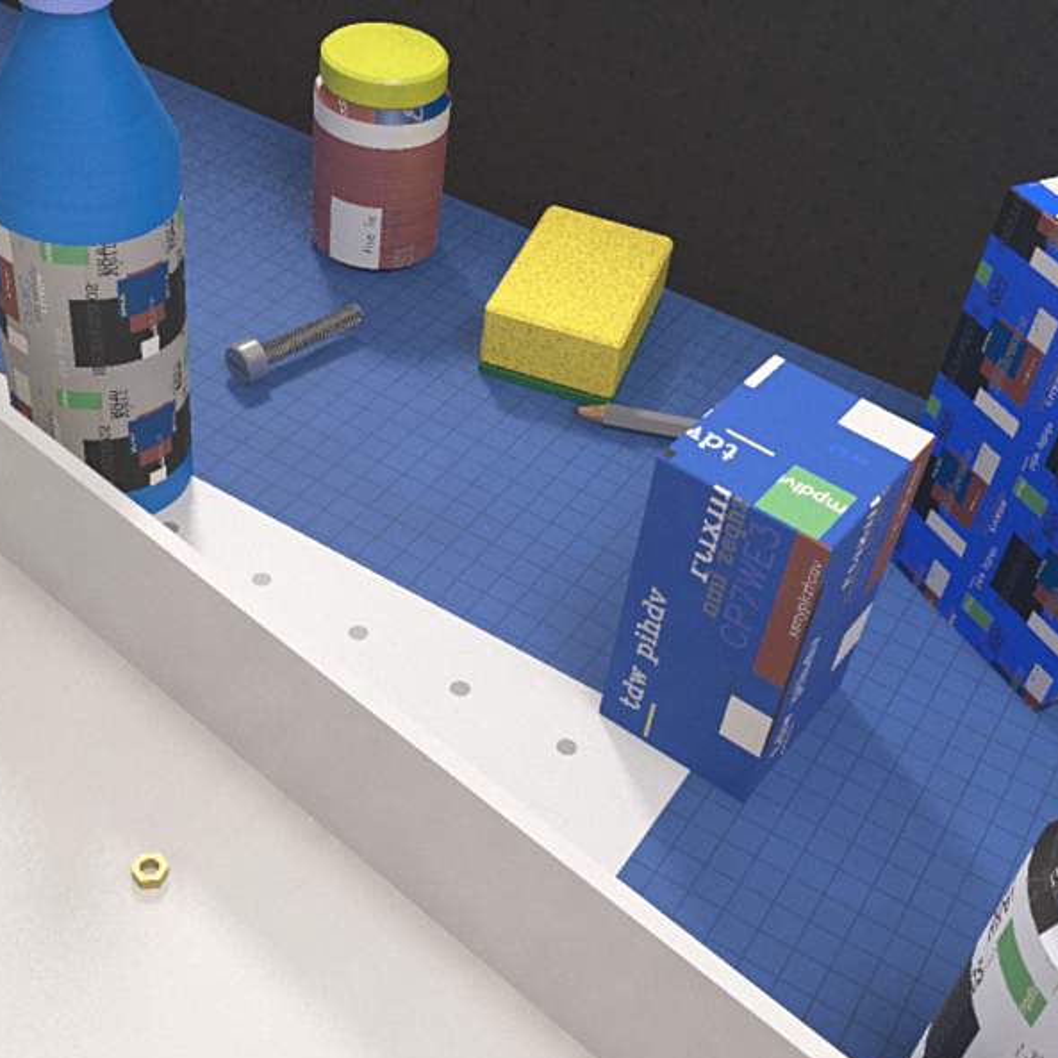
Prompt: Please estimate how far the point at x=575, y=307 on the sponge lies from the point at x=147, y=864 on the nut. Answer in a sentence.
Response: The Euclidean distance from the point at x=575, y=307 on the sponge to the point at x=147, y=864 on the nut measures 312 millimeters.

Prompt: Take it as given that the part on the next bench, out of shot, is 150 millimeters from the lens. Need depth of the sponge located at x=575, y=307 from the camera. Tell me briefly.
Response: The sponge located at x=575, y=307 sits 669 millimeters from the camera.

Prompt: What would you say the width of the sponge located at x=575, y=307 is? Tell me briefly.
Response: The sponge located at x=575, y=307 measures 69 millimeters across.

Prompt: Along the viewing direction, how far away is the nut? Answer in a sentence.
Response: Along the camera's viewing axis, the nut is 478 millimeters out.

